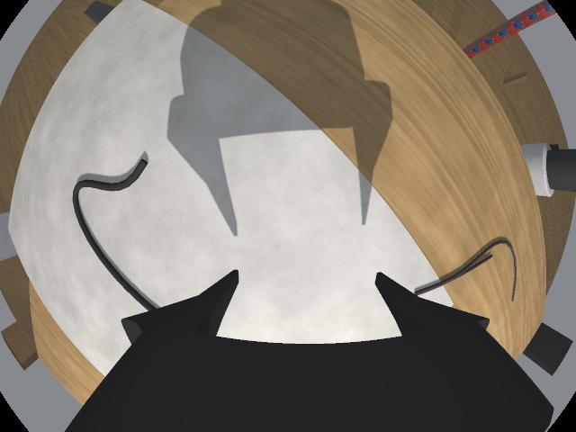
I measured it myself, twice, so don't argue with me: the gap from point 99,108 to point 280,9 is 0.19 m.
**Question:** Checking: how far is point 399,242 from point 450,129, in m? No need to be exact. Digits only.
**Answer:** 0.12

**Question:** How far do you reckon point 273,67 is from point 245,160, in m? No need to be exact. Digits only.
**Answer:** 0.08

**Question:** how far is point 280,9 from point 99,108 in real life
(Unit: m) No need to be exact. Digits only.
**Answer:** 0.19

